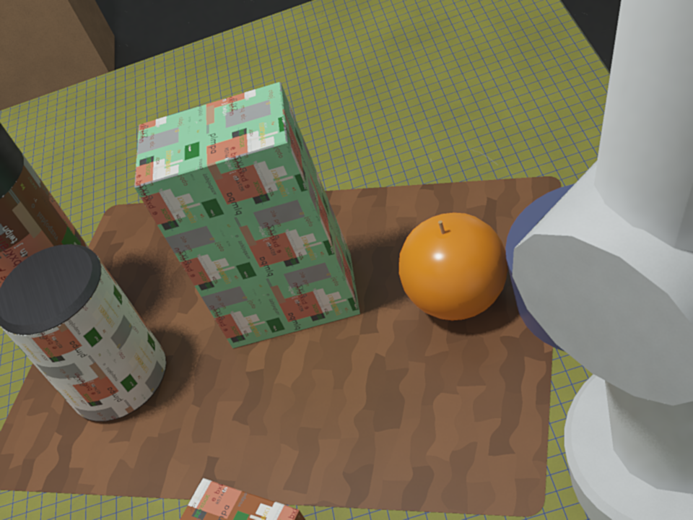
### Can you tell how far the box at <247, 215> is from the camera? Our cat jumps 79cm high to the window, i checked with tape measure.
56.7cm

